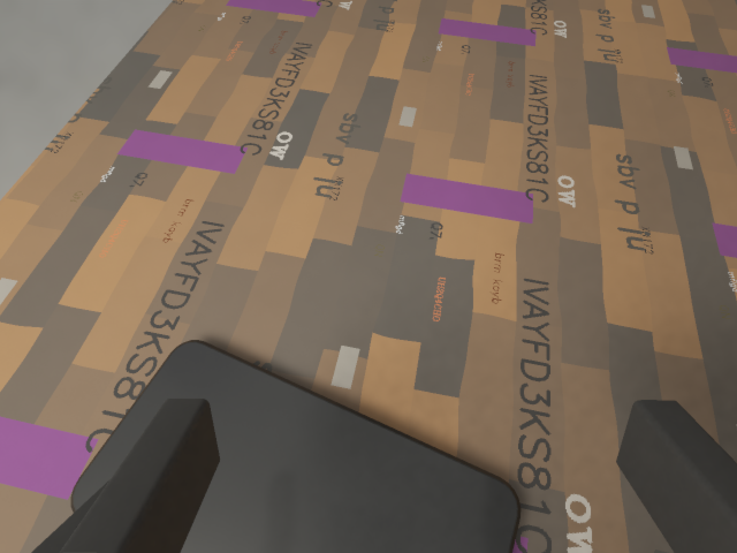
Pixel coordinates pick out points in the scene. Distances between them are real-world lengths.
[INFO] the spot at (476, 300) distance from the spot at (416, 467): 0.082 m
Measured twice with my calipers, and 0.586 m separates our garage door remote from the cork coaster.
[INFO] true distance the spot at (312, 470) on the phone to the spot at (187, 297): 0.101 m
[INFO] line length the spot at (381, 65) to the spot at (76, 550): 0.305 m
